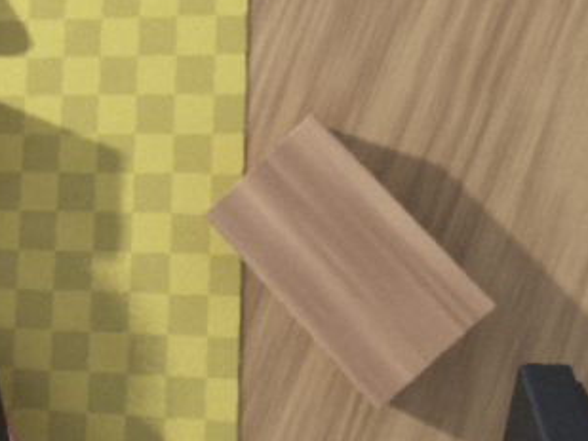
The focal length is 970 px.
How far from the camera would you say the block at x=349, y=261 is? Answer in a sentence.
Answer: The z-distance from the camera to the block at x=349, y=261 is 282 mm.
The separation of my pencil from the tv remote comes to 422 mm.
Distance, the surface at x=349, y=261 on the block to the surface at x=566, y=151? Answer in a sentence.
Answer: Measured point to point, the surface at x=349, y=261 on the block and the surface at x=566, y=151 are 76 mm apart.
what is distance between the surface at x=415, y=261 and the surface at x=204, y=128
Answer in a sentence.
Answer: In the real scene, the surface at x=415, y=261 and the surface at x=204, y=128 are separated by 82 mm, point to point.
